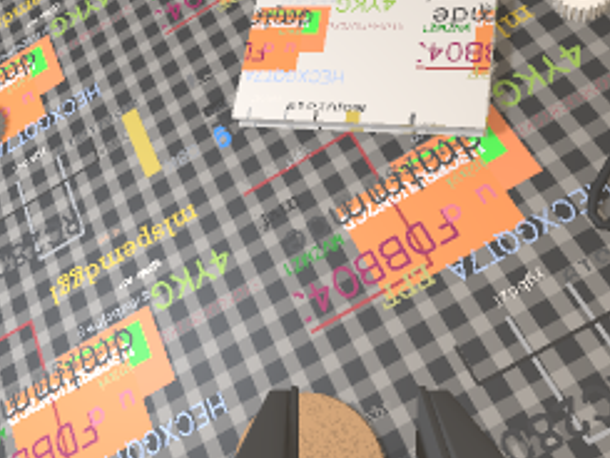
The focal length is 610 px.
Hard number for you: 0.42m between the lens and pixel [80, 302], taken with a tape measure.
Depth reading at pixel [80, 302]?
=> 0.42m
